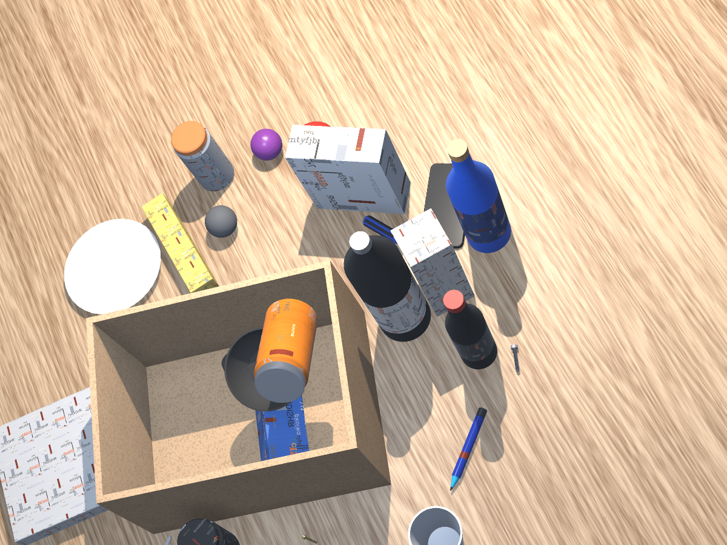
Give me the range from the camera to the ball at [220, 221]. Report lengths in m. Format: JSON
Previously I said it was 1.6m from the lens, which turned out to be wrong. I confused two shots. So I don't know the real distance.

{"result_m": 2.26}

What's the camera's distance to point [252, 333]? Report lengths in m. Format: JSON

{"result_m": 2.05}

